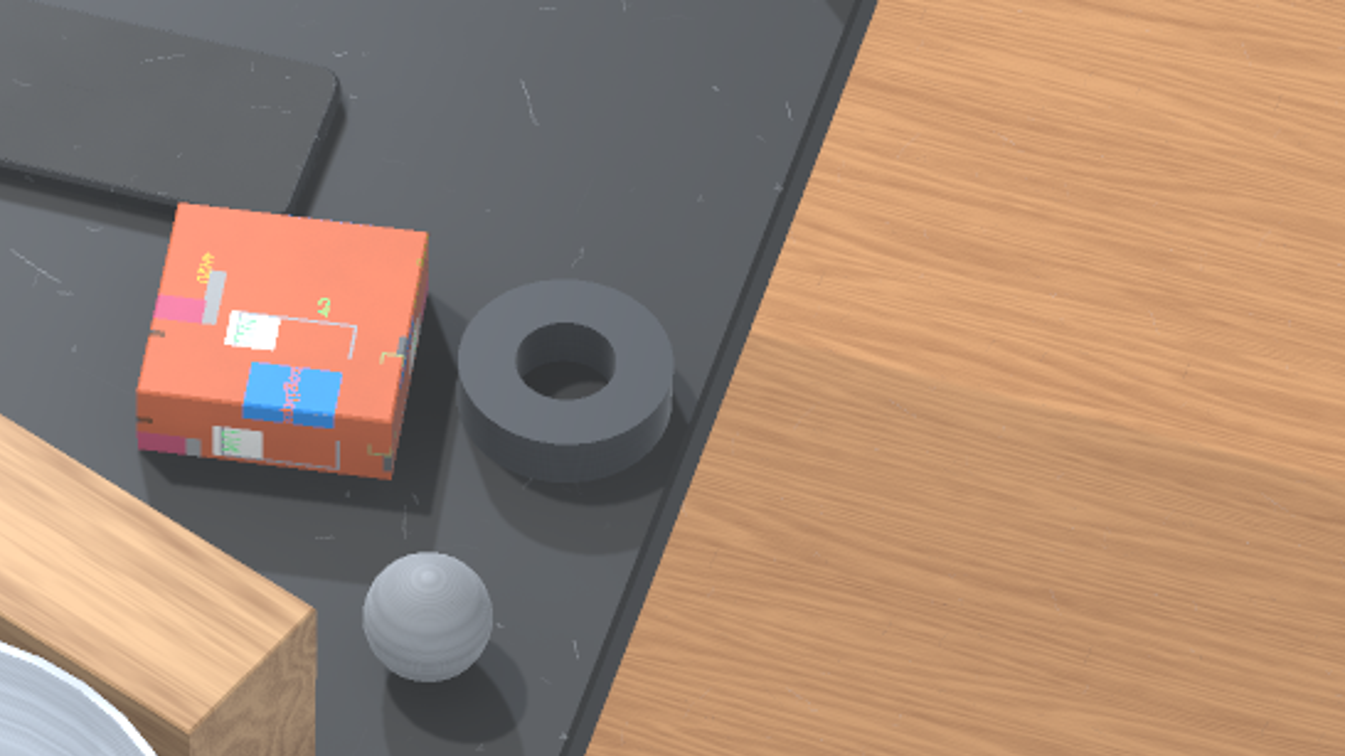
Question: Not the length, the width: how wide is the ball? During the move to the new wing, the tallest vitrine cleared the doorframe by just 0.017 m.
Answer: Looks like 0.04 m.

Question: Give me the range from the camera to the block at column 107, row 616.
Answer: 2.41 m.

